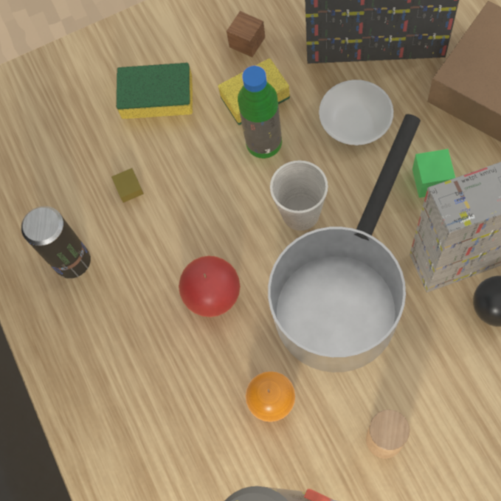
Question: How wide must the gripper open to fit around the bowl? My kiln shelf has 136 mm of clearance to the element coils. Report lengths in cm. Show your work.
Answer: Distance from the camera ≈ 116.1 cm
Edges: (319, 112), (392, 112)
Size in the image = 392 − 319 = 73 px
Focal length ≈ 810 px
Real size = distance from the camera × size in the image / focal length = 116.1 × 73 / 810 = 10.5 cm
